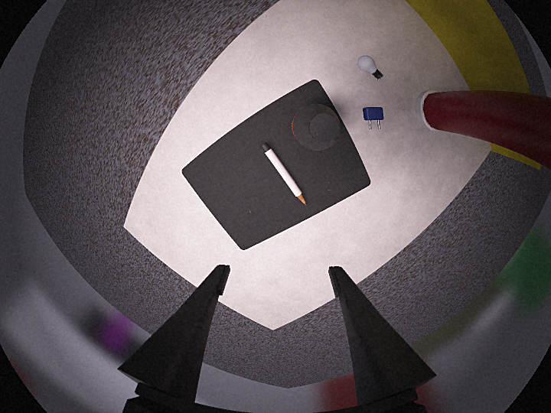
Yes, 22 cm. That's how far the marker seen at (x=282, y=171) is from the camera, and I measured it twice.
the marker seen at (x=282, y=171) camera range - 22 cm
